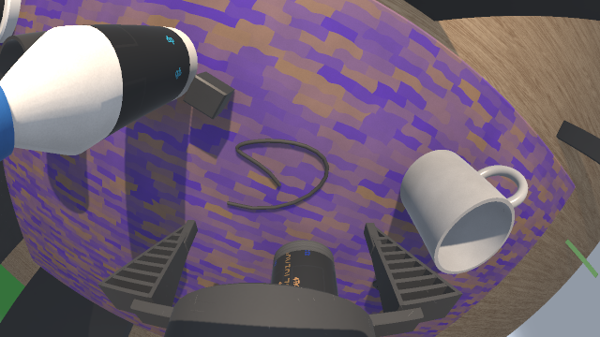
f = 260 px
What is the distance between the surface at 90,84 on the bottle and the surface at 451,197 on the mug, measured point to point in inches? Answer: 8.4 inches
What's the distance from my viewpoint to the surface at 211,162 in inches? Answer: 8.5 inches
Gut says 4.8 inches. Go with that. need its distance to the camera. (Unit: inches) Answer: 8.5 inches
